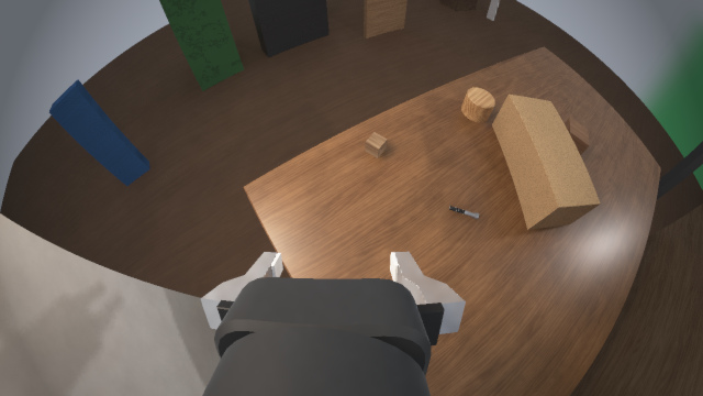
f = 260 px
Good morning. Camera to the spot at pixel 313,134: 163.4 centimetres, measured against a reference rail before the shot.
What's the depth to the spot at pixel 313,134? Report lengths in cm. 163.4 centimetres.
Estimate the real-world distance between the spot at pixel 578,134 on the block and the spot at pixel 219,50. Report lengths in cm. 230.8 centimetres.
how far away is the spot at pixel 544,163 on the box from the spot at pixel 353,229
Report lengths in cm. 29.5 centimetres.
